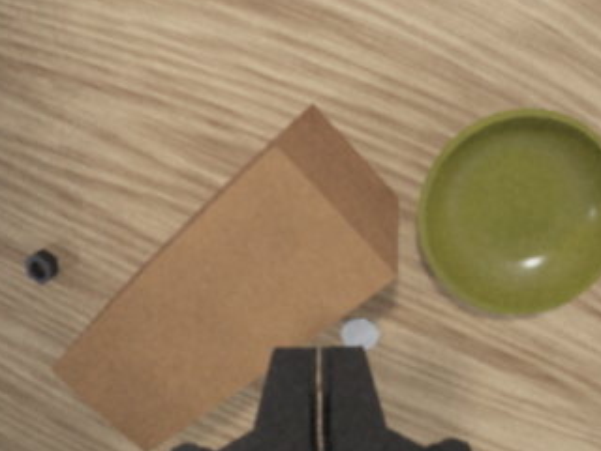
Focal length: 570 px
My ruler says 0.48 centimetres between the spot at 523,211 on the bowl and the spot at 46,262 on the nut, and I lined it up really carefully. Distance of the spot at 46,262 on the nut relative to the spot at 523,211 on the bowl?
That 0.48 centimetres doesn't fit this picture. I'd estimate 23.2 centimetres.
